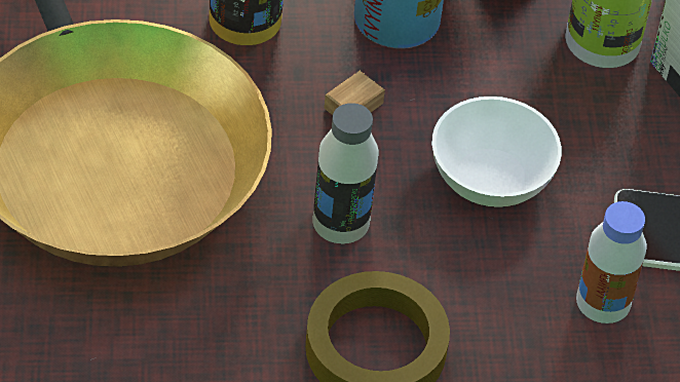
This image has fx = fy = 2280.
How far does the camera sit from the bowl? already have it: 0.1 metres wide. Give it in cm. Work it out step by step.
Physical size ~ 10.0 cm (your figure)
Endpoints: (433, 151), (561, 151)
Size in pixels = 561 - 433 = 128 px
Depth = focal length * physical size / size in pixels = 2280 * 10.0 / 128 = 178.1 cm
